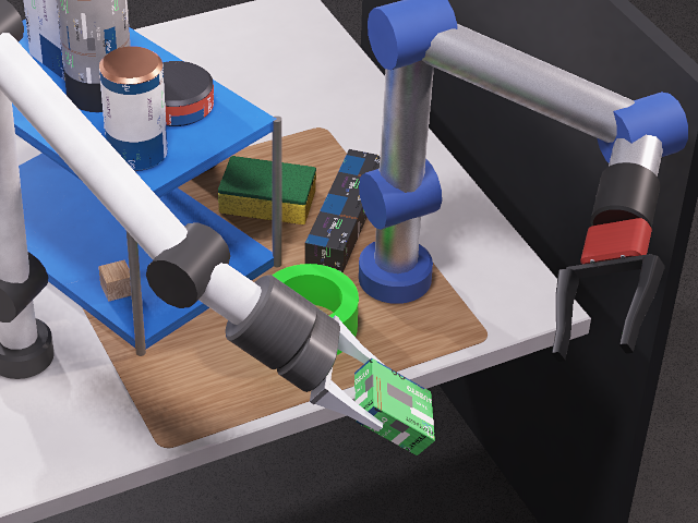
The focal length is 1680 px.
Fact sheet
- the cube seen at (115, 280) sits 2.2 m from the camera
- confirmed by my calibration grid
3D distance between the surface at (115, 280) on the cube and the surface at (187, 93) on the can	0.3 m
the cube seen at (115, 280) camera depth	2.2 m
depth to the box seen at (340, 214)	2.3 m
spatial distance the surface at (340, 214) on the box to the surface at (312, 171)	0.1 m
